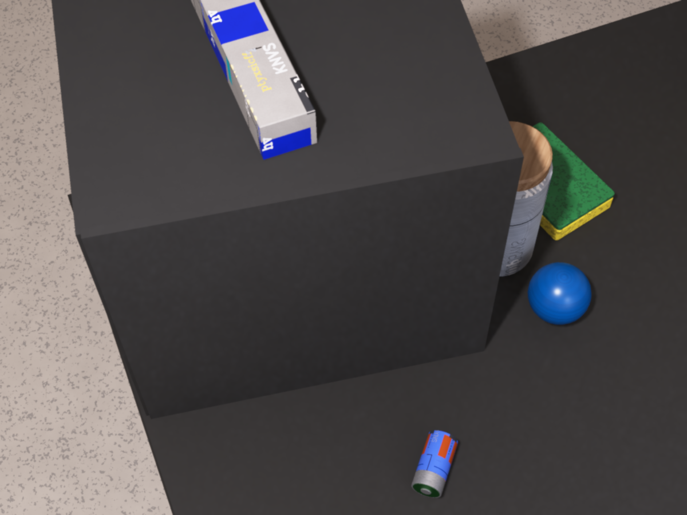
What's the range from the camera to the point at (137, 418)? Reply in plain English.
The distance between the lens and the point at (137, 418) is 63.2 inches.

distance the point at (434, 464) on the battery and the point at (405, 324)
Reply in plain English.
Straight-line distance, the point at (434, 464) on the battery to the point at (405, 324): 4.7 inches.

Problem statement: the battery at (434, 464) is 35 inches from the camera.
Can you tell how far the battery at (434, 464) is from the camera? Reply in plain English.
The camera is separated from the battery at (434, 464) by 35 inches.

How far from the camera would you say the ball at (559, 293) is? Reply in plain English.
In camera coordinates, the ball at (559, 293) has a depth of 37.2 inches.

